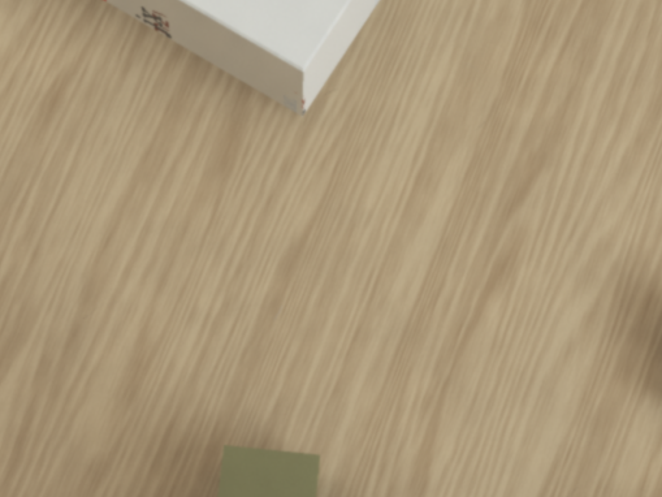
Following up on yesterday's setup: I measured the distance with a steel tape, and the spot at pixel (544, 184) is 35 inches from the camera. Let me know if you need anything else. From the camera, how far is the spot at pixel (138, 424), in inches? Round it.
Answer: 34
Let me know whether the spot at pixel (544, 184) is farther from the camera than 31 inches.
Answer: yes
